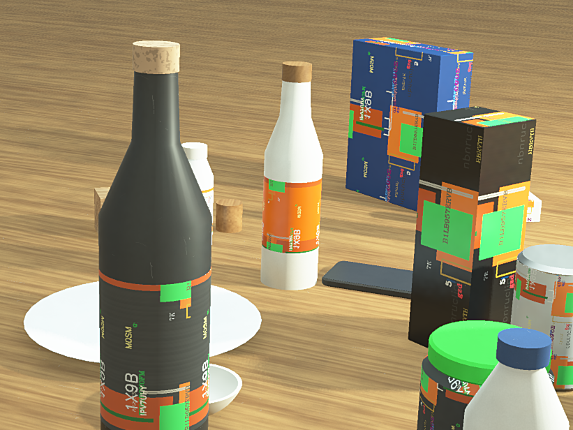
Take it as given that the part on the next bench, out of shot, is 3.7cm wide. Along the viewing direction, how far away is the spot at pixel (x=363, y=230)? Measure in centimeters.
138.2cm
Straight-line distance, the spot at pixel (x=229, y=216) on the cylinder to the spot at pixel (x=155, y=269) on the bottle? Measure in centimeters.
61.8cm
